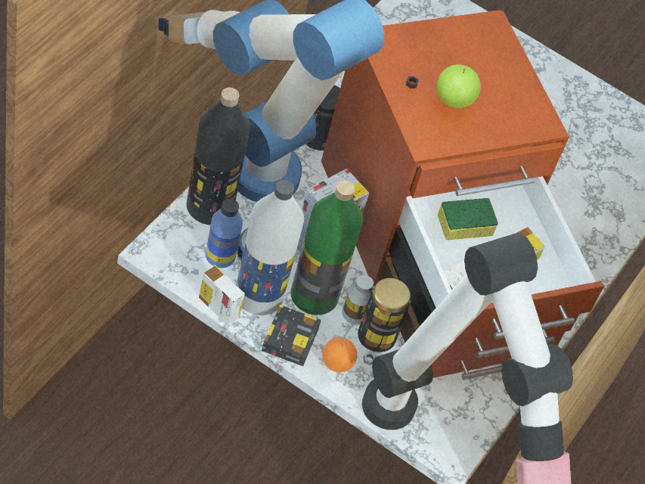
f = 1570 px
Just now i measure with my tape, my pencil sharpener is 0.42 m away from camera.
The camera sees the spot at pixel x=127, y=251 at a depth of 2.8 m.
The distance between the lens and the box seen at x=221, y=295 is 2.7 m.
